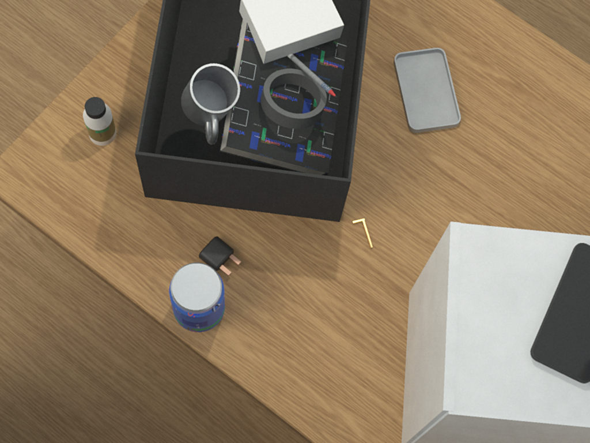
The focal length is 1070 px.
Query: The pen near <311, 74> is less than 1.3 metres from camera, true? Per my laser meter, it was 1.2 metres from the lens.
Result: Yes.
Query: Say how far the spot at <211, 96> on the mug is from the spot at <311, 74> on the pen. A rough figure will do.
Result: ~0.1 metres.
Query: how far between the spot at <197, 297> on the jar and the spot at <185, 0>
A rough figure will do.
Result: ~0.4 metres.
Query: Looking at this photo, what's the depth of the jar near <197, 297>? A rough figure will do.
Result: ~1.1 metres.
